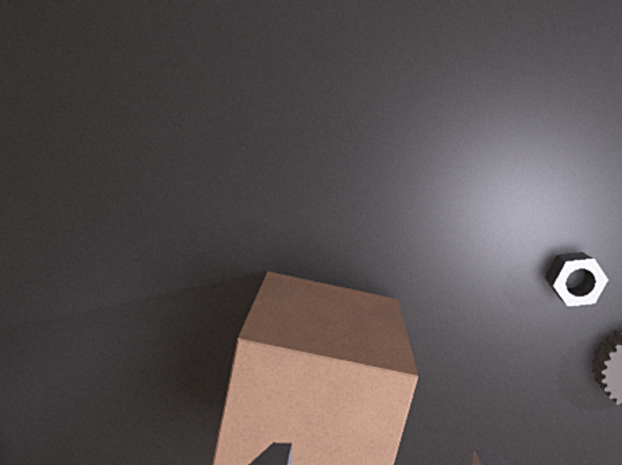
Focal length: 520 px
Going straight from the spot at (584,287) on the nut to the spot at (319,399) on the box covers 16.8cm.
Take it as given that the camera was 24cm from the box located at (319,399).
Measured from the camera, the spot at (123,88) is 30.4cm away.
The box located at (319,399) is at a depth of 24cm.
